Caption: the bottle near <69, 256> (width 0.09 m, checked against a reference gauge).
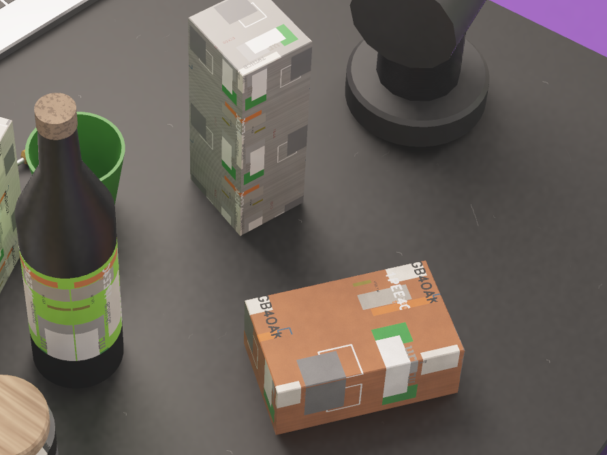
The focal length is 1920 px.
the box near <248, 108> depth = 1.88 m
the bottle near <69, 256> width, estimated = 0.09 m
